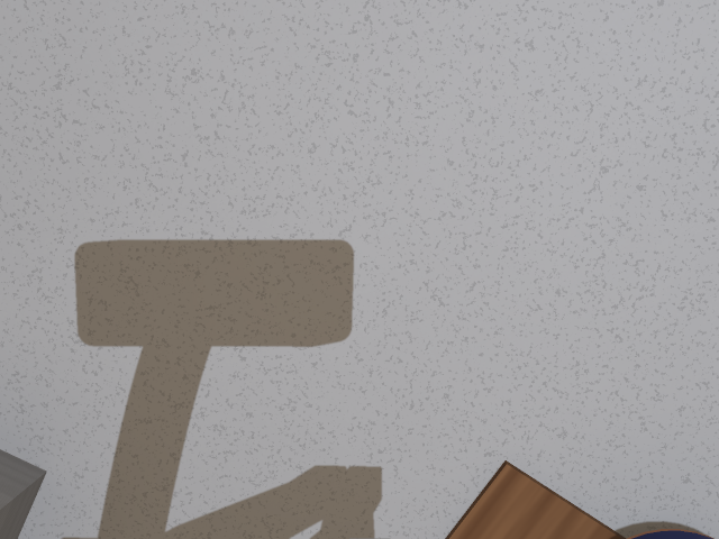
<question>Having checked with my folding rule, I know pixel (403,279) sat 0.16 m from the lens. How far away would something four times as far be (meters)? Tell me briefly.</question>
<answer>Going by the figure you gave, it's 0.64 m.</answer>
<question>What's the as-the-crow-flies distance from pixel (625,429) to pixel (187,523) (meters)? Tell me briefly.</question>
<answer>It comes to 0.132 m.</answer>
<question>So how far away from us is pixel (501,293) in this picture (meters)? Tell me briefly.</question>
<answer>Depth: 0.158 m.</answer>
